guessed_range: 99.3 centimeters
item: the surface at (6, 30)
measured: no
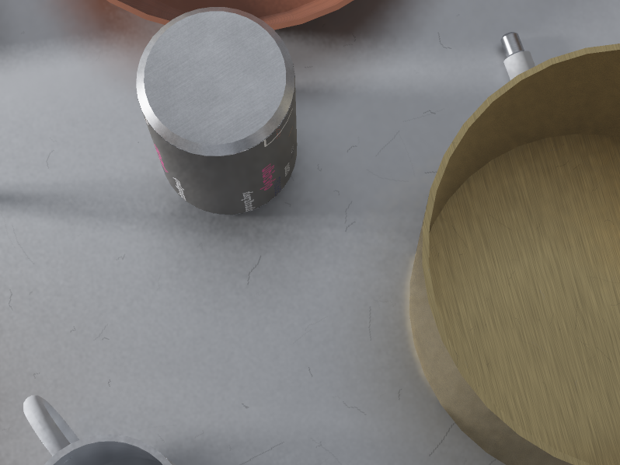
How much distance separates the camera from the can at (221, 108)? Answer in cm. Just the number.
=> 59.2
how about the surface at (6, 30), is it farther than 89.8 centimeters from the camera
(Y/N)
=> N.
